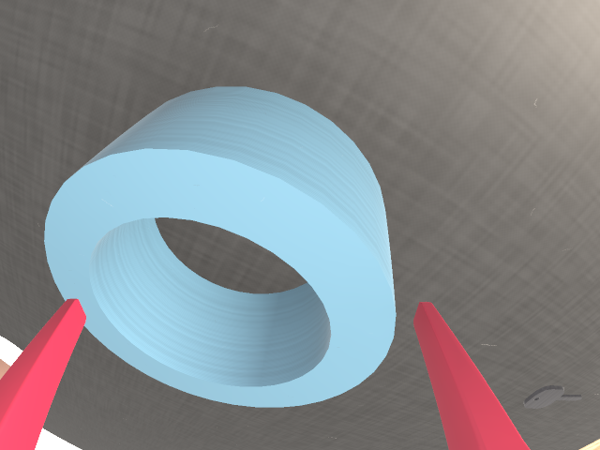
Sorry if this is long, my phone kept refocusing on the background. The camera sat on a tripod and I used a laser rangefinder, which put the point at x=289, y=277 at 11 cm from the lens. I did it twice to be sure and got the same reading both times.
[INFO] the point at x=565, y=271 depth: 10 cm
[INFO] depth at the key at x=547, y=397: 14 cm
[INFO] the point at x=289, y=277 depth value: 11 cm
